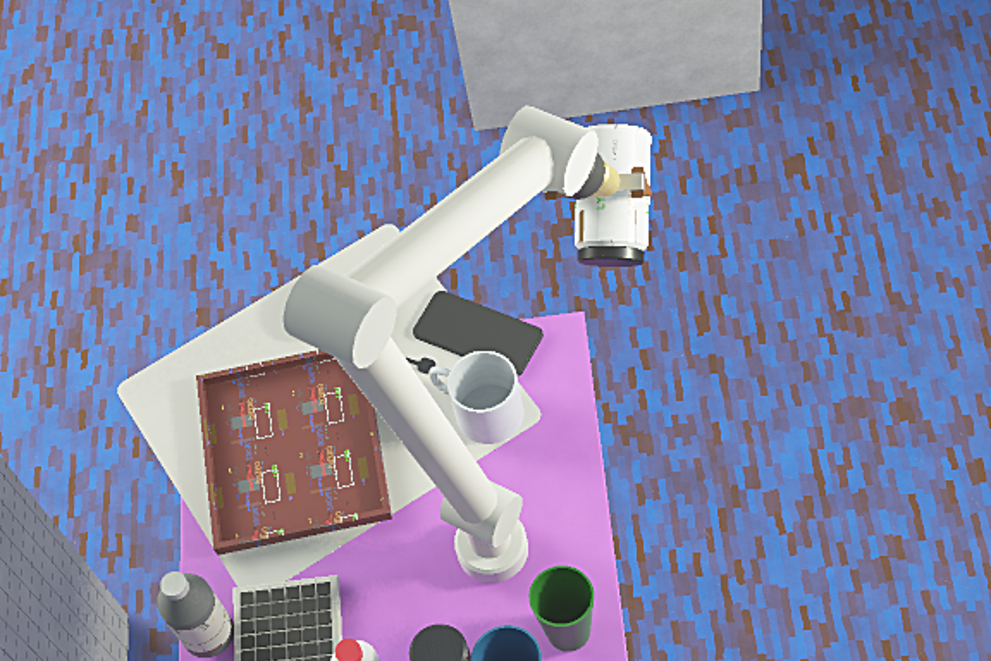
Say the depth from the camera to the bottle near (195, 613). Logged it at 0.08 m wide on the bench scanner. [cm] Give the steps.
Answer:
Real span ≈ 8.0 cm (as stated)
Opposite edges: (173, 629), (216, 597)
Apparent span = √((216 - 173)² + (629 - 597)²) = 54 px
Focal length ≈ 1700 px
Distance from the camera = focal length × real span / apparent span = 1700 × 8.0 / 54 = 251.9 cm
